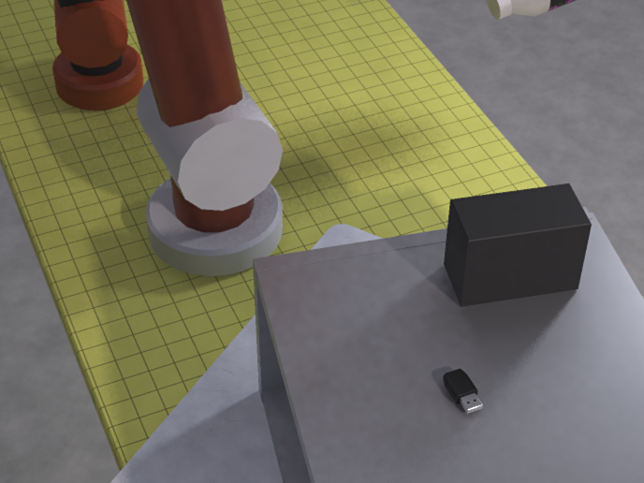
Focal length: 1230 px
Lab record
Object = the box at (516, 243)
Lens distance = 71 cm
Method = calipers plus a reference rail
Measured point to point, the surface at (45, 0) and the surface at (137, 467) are 58 cm apart.
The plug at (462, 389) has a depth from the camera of 68.1 cm.
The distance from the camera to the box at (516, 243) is 71 cm.
